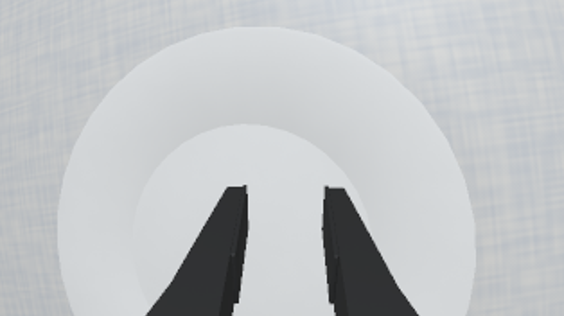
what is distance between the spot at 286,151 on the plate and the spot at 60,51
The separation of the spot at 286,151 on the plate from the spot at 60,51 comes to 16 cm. 16 cm
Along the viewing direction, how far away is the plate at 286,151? ~21.8 cm
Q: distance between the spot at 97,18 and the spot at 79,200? ~10.9 cm
